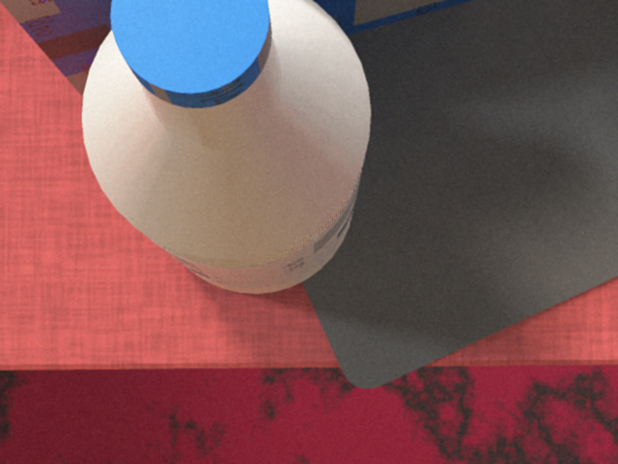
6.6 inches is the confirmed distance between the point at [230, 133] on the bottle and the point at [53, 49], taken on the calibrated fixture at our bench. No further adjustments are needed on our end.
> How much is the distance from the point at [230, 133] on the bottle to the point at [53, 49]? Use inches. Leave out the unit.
6.6
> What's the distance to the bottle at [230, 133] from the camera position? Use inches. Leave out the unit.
13.5
